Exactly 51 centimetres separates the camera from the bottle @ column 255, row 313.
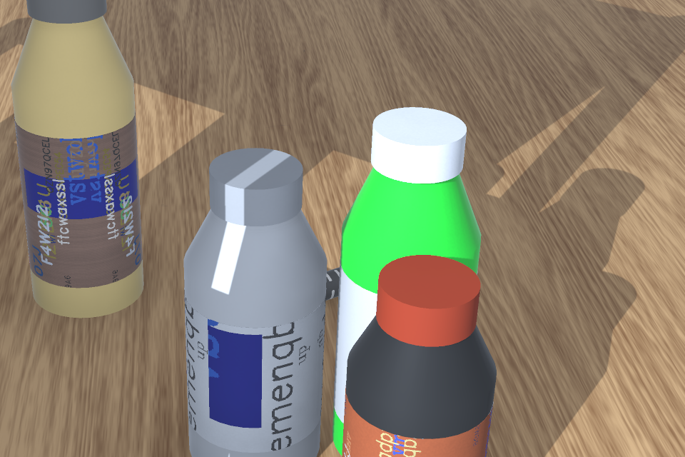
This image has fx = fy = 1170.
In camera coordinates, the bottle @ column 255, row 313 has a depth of 51 centimetres.
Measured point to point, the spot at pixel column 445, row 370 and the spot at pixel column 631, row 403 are 20.3 centimetres apart.
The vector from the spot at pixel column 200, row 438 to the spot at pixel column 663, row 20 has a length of 79.7 centimetres.
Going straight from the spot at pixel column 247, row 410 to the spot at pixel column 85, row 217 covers 17.1 centimetres.
